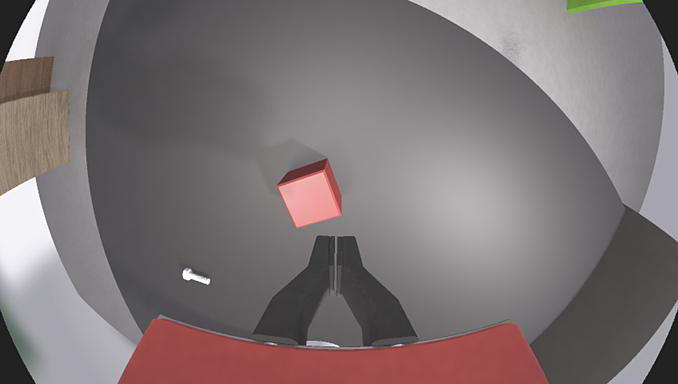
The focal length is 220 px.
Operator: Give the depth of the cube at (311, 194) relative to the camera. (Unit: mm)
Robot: 153
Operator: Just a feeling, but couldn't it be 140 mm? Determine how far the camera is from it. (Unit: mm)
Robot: 153
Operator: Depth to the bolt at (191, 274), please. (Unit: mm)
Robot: 227
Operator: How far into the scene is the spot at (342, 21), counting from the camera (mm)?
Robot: 139
